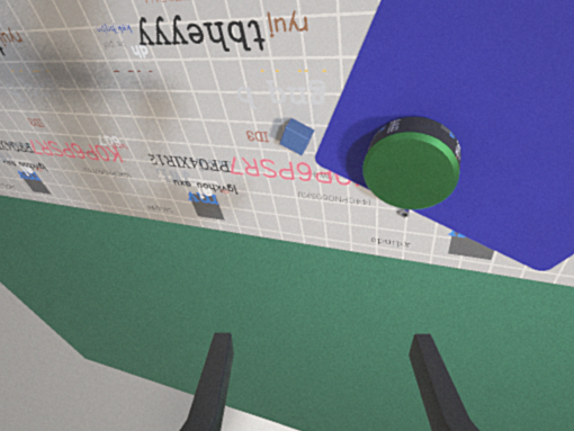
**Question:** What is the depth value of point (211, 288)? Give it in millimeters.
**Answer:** around 2656 mm

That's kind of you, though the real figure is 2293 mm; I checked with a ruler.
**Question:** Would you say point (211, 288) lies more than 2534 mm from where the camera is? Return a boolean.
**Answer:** false

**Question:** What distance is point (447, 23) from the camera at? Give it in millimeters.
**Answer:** around 241 mm

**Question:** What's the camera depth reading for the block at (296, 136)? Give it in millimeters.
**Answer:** around 321 mm

